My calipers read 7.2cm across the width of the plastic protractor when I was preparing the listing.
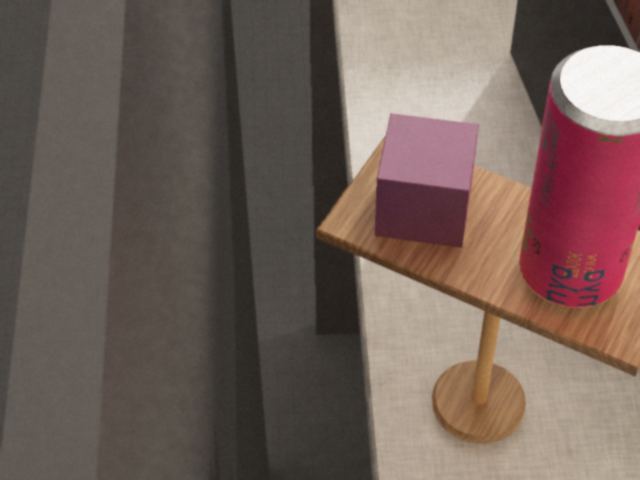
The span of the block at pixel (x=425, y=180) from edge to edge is 4.6cm.
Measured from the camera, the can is 58.5cm away.
